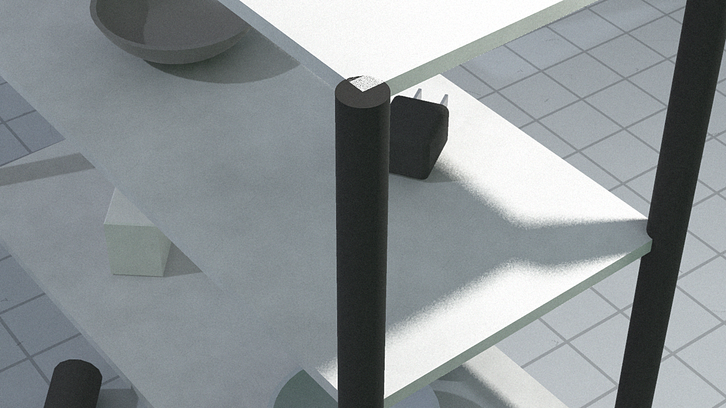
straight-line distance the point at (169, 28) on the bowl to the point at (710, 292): 13 in
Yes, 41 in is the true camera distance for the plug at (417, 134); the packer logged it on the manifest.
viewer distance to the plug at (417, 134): 41 in
